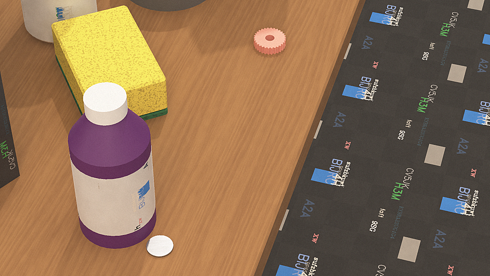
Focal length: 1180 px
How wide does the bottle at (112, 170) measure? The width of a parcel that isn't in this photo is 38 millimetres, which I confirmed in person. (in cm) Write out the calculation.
Distance from the camera: about 85.1 cm
Edges: (72, 170), (152, 159)
Size in pixels = sqrt((152 - 72)^2 + (170 - 159)^2) = 81 px
Physical size = distance from the camera * size in pixels / focal length = 85.1 * 81 / 1180 = 5.8 cm
